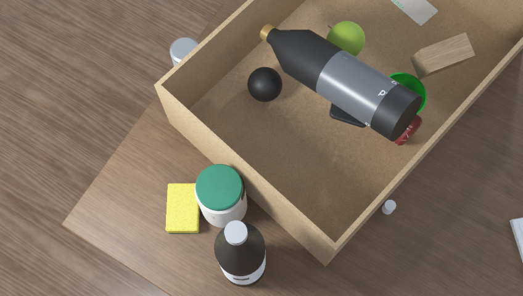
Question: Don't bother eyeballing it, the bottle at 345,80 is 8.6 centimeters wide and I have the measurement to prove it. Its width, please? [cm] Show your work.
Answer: True span ≈ 8.6 cm (from the question)
So the width is 8.6 cm.
